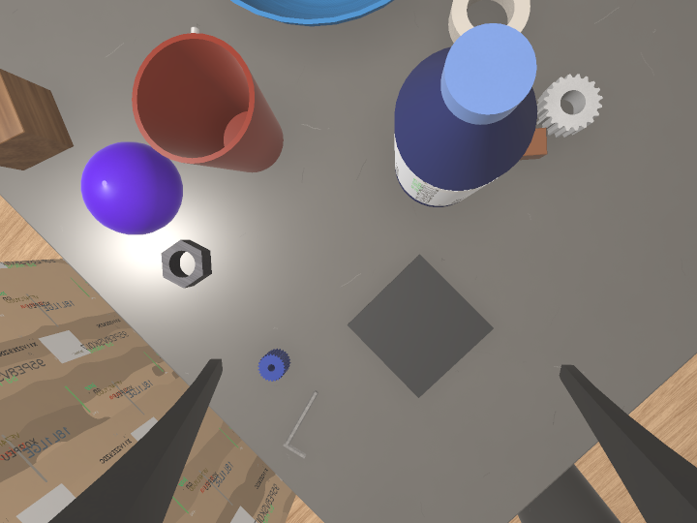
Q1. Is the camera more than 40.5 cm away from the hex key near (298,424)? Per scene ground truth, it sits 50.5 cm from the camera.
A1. yep

